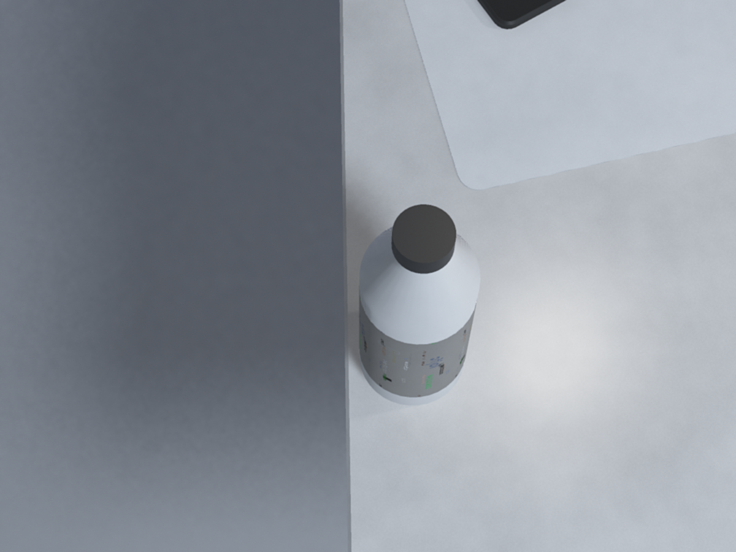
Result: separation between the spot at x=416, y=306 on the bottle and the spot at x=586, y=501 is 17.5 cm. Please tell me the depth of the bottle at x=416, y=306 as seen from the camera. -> 71 cm
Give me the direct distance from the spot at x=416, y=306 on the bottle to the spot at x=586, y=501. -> 17.5 cm
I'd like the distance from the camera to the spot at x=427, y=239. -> 68.3 cm
